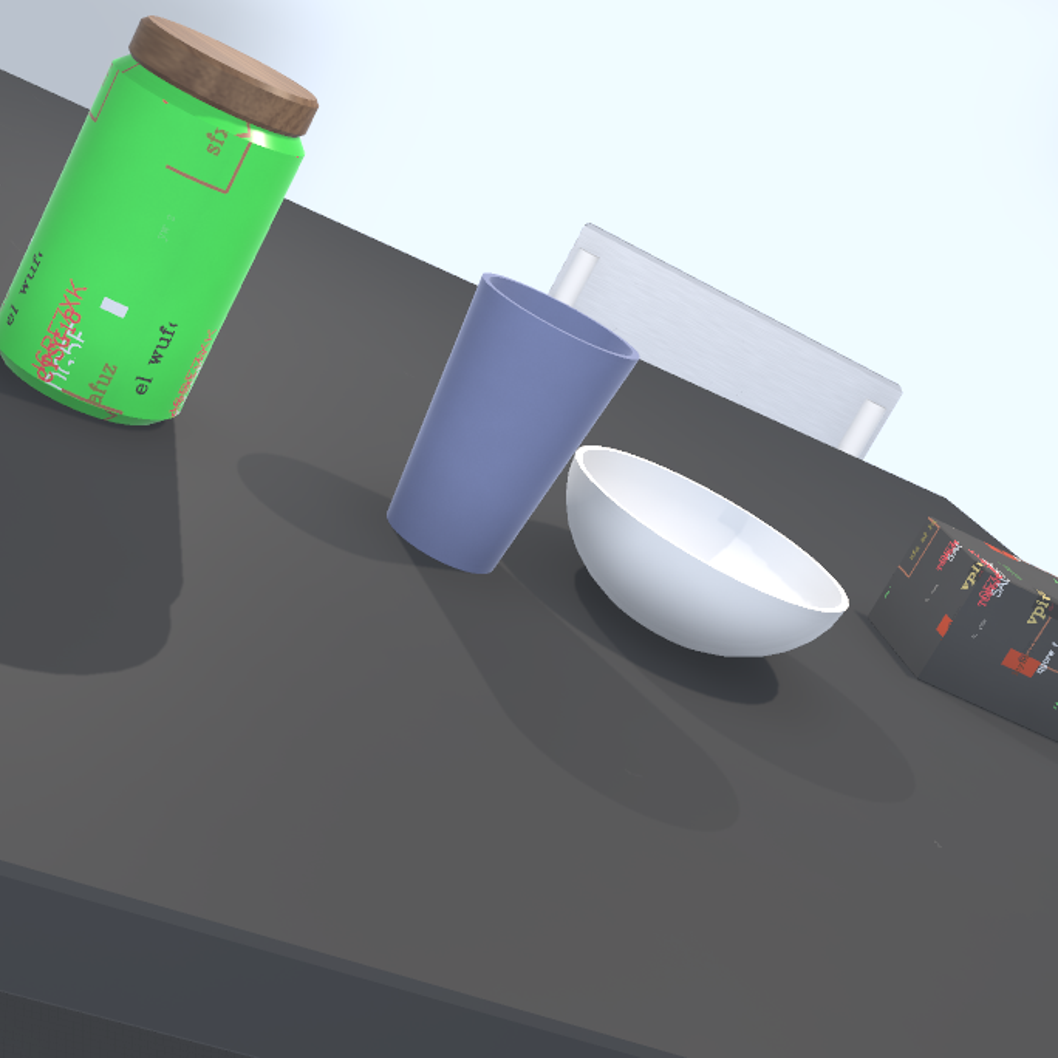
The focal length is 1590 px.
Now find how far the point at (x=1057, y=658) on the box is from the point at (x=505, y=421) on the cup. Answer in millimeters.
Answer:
about 370 millimeters
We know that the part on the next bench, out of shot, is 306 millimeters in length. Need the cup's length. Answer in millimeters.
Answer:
about 117 millimeters
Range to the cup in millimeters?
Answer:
about 594 millimeters
